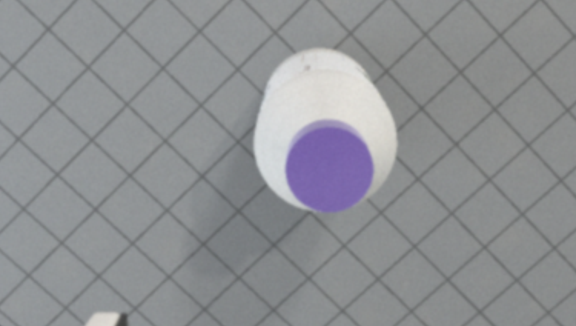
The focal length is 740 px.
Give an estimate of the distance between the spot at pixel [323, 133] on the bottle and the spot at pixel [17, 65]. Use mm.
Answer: around 190mm
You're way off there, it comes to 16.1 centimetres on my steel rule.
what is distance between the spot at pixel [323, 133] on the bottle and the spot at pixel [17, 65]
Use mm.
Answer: 161mm
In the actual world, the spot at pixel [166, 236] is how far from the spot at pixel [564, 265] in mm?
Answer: around 177mm
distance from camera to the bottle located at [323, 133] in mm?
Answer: around 207mm
